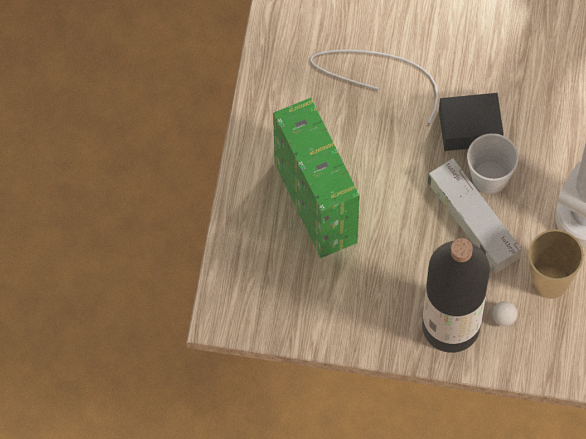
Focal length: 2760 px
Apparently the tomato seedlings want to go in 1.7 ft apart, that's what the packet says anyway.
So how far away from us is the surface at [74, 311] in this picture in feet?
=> Close to 16.3 ft.
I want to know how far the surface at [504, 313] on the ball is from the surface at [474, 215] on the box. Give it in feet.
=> It comes to 0.5 ft.
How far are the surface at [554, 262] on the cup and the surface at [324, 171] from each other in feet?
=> 1.3 ft or so.
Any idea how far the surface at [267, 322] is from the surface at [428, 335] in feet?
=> It's about 0.8 ft.
